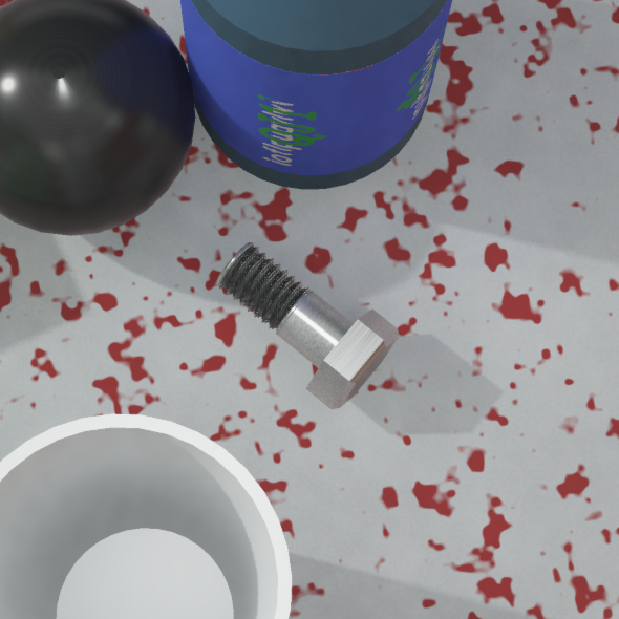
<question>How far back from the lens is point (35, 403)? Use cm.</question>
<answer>58 cm</answer>
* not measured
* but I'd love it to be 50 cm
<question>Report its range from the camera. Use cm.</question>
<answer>58 cm</answer>
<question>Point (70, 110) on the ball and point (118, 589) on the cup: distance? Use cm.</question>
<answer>13 cm</answer>
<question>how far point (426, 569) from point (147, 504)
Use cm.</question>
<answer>8 cm</answer>
